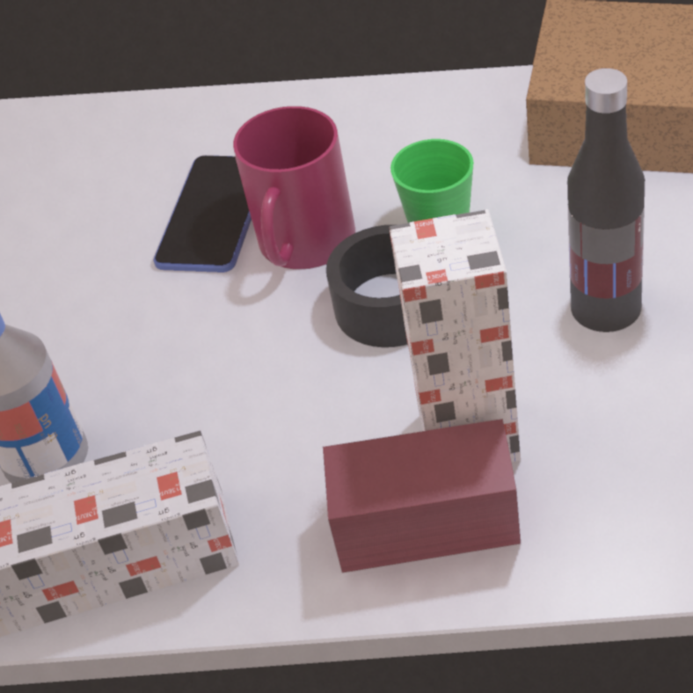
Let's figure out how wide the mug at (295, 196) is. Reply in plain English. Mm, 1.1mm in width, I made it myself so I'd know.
That 1.1mm doesn't fit this picture. I'd estimate 85mm.

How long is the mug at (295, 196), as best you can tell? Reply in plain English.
About 140mm, I think.

